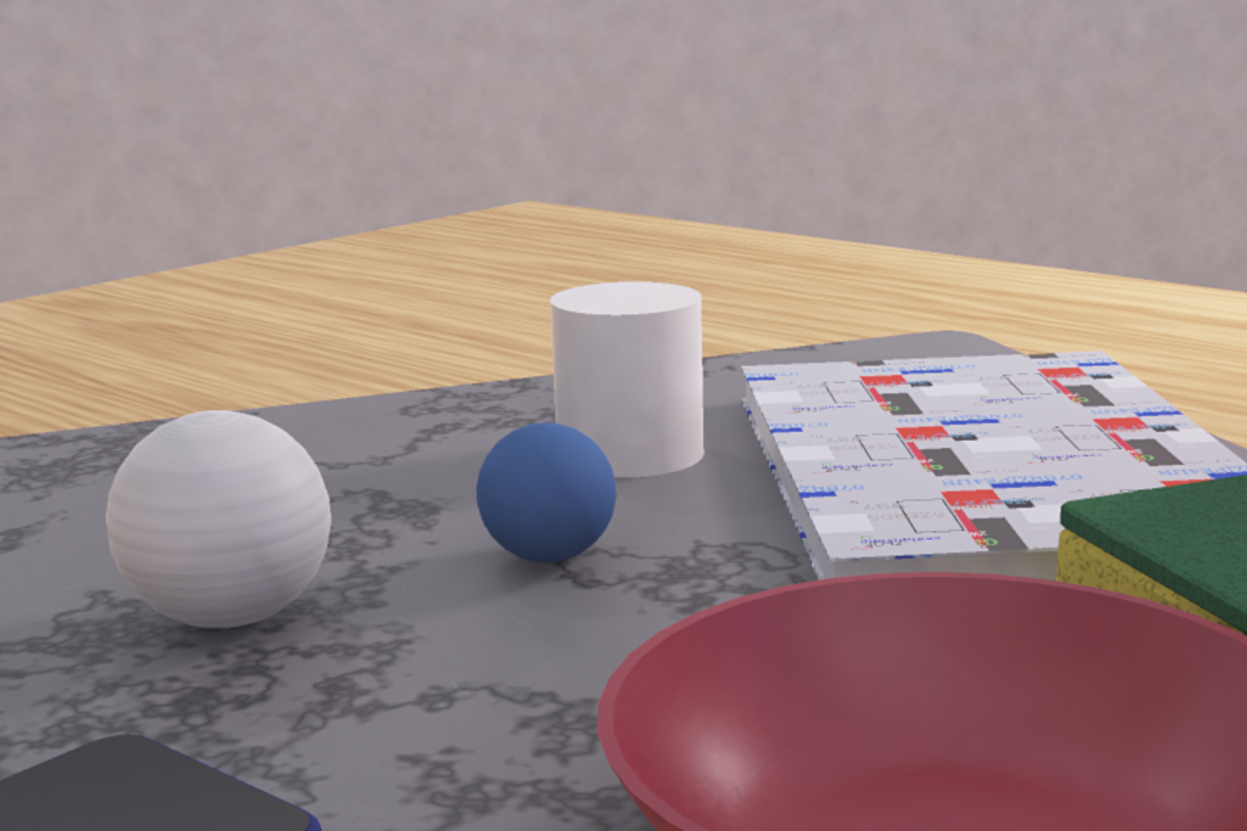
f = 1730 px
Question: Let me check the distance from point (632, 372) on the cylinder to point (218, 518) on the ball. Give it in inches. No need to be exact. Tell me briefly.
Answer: Straight-line distance, point (632, 372) on the cylinder to point (218, 518) on the ball: 7 inches.

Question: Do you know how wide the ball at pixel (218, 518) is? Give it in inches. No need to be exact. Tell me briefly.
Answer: The ball at pixel (218, 518) measures 2 inches across.

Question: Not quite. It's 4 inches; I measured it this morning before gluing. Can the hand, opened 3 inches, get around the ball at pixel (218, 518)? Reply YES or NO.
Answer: NO

